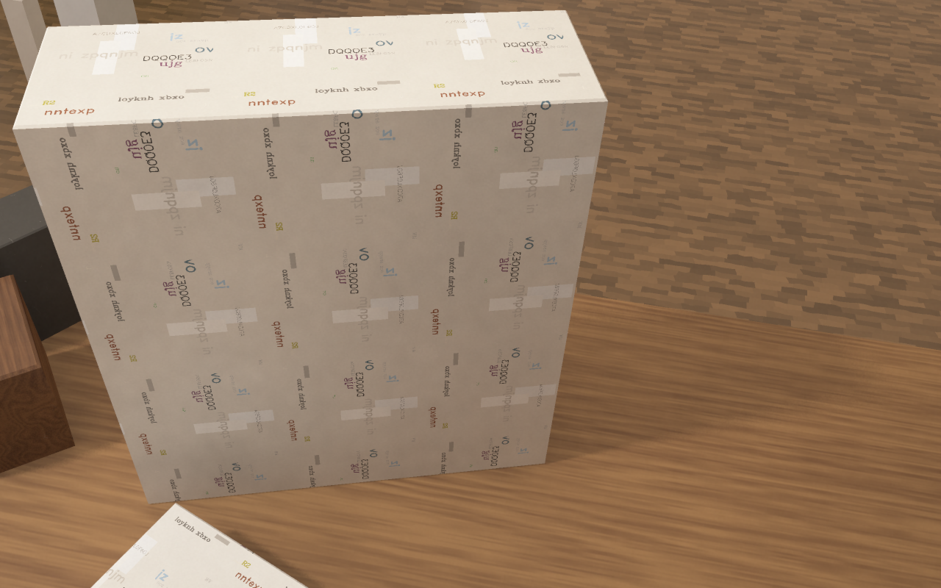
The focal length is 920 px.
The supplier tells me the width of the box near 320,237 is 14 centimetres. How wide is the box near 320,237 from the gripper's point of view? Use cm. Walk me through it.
True size = 14.0 cm (given)
No estimate is needed, so the answer is 14.0 cm.
